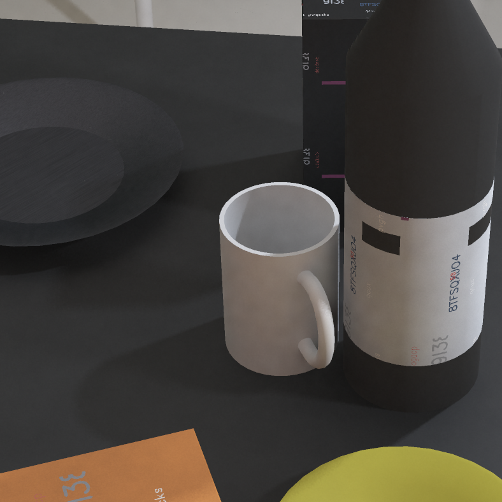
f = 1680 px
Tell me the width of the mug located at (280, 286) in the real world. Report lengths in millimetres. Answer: 73 millimetres
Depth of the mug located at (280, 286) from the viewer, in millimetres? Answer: 1029 millimetres
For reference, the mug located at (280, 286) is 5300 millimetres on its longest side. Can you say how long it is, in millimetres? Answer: That 5300 millimetres doesn't fit this picture. I'd estimate 123 millimetres.
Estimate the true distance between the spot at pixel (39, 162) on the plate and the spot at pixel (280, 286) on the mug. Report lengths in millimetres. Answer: 300 millimetres
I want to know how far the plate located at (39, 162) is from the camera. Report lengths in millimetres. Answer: 1246 millimetres
